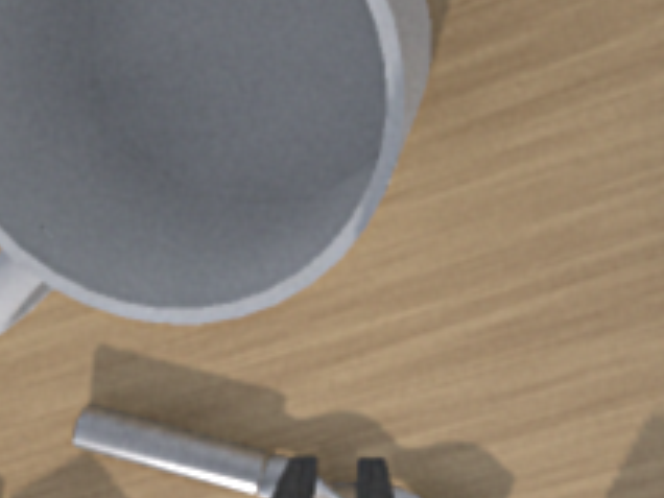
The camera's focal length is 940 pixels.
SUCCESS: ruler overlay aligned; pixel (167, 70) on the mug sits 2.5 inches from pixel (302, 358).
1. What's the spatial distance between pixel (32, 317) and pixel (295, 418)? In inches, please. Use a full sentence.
Going straight from pixel (32, 317) to pixel (295, 418) covers 2.3 inches.
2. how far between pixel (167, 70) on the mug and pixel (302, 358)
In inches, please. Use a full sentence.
The segment joining pixel (167, 70) on the mug and pixel (302, 358) has a length of 2.5 inches.
